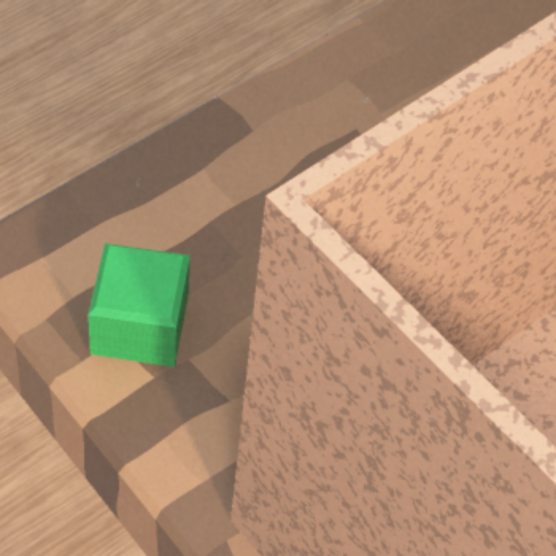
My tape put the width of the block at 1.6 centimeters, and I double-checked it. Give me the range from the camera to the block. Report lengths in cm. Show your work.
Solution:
Real size ≈ 1.6 cm, as given
Opposite edges: (93, 297), (185, 311)
Size in pixels = √((185 − 93)² + (311 − 297)²) = 93 px
Focal length ≈ 1580 px
Distance = focal length × real size ÷ size in pixels = 1580 × 1.6 ÷ 93 = 27.2 cm
